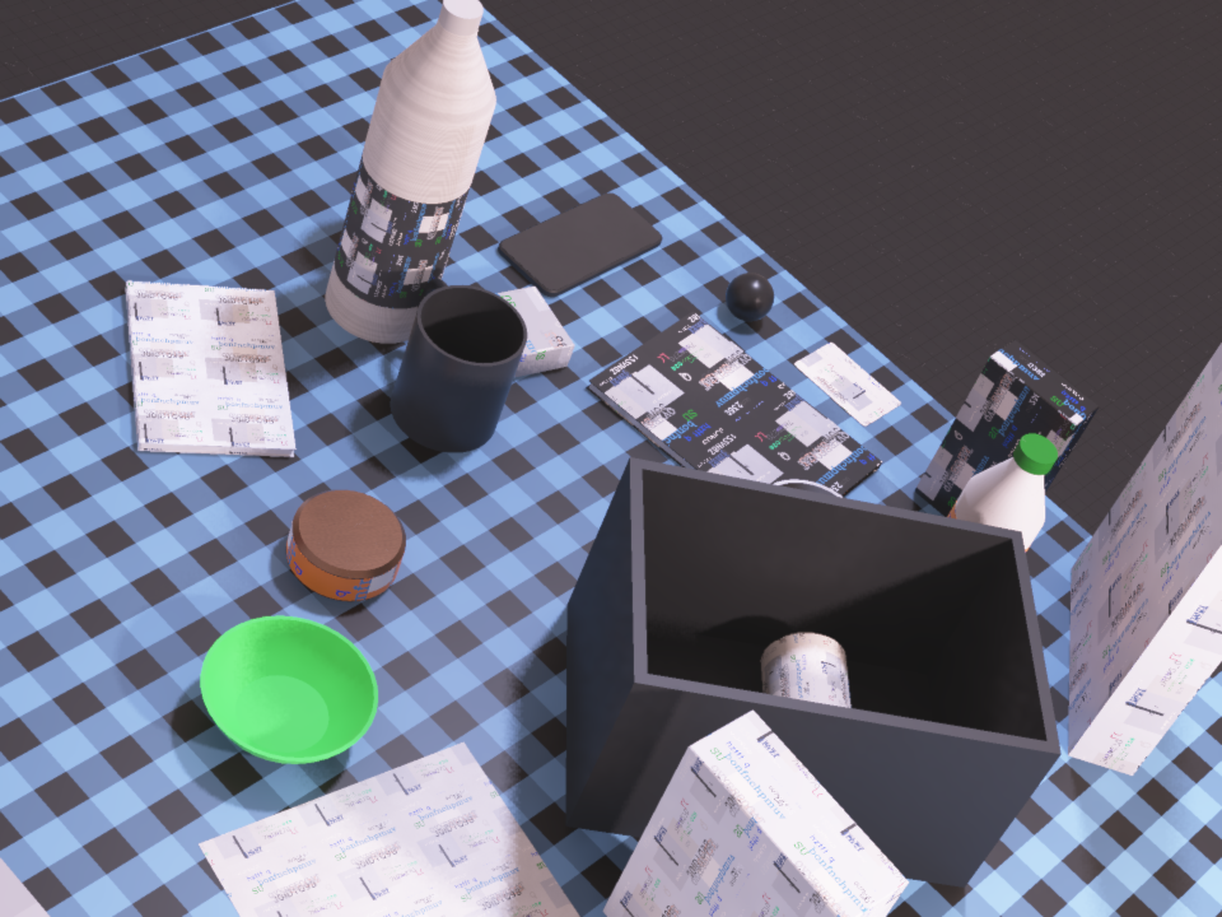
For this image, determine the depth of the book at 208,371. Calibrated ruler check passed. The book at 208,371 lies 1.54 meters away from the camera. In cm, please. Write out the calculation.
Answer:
Distance ≈ 154.0 cm (your figure)
So the depth is 154.0 cm.
